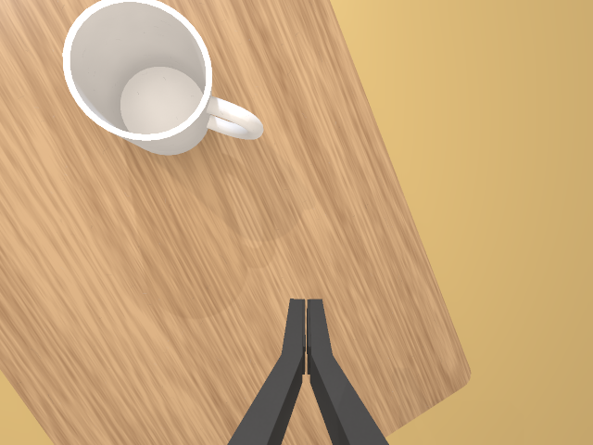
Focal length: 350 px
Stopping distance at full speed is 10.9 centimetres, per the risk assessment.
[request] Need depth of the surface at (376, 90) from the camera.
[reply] Depth: 31.7 centimetres.
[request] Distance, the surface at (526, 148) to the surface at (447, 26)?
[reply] About 14.8 centimetres, straight-line.
